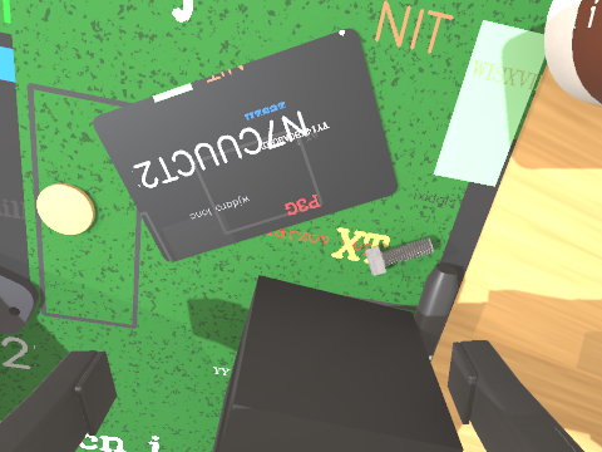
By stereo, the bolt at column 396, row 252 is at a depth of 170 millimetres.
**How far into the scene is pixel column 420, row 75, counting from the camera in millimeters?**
about 149 millimetres

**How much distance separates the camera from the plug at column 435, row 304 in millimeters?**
about 173 millimetres

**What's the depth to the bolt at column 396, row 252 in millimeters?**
170 millimetres

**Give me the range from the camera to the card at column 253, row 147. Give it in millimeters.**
about 159 millimetres

